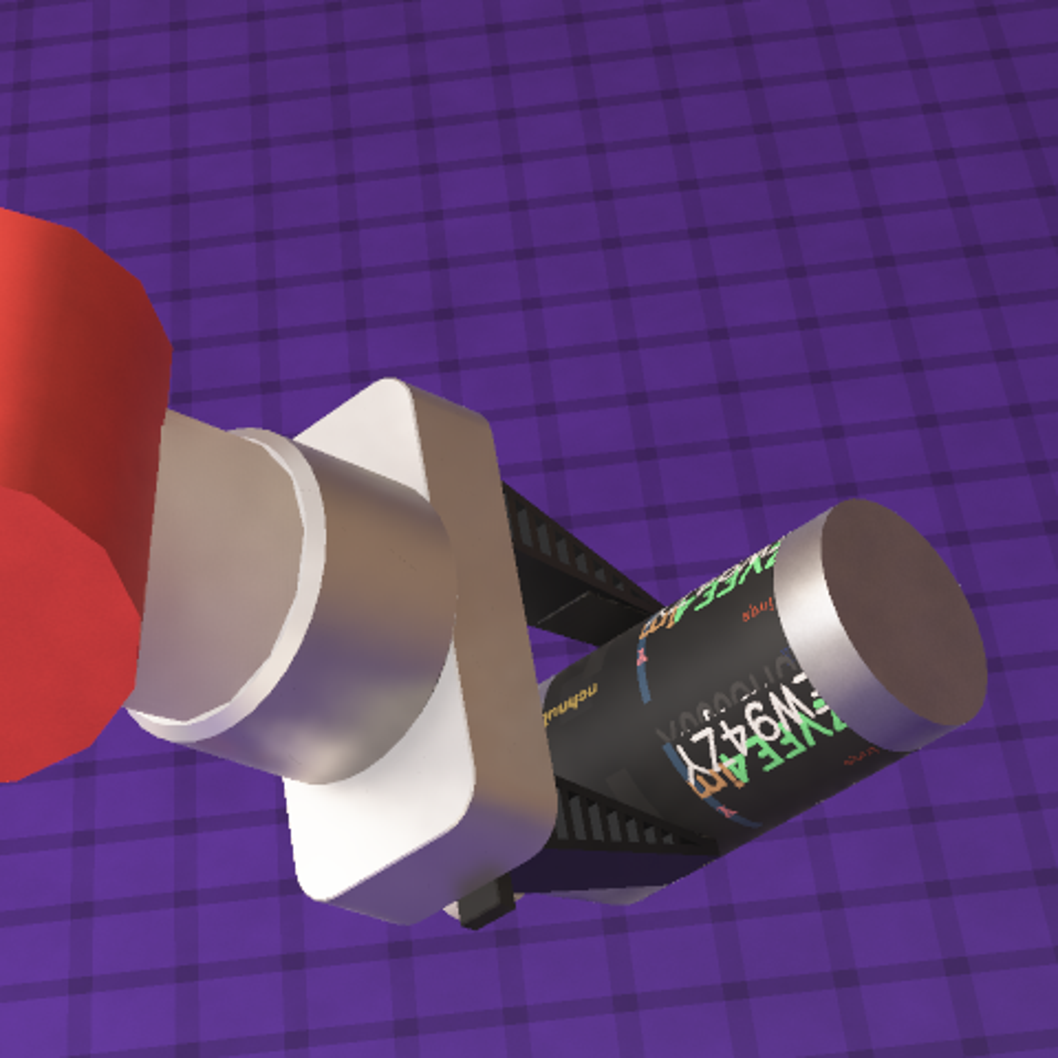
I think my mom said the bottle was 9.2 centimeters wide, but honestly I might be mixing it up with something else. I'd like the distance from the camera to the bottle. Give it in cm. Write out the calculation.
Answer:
Actual span ≈ 5.9 cm
Edges: (702, 588), (828, 797)
Span in pixels = √((828 - 702)² + (797 - 588)²) = 244 px
Focal length ≈ 3810 px
Distance from the camera = focal length · actual span / span in pixels = 3810 · 5.9 / 244 = 92.1 cm
